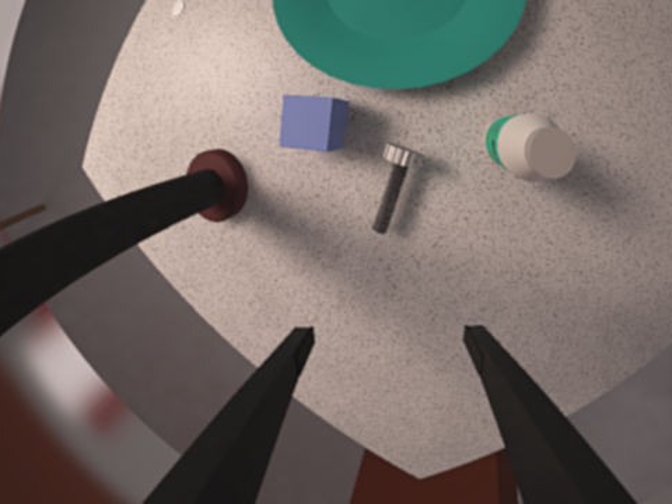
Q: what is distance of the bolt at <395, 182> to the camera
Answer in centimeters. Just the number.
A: 28.3
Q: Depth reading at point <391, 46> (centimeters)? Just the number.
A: 25.2
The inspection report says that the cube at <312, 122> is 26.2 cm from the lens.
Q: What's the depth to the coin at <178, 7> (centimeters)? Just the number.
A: 29.7
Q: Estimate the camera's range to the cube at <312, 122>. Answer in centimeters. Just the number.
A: 26.2
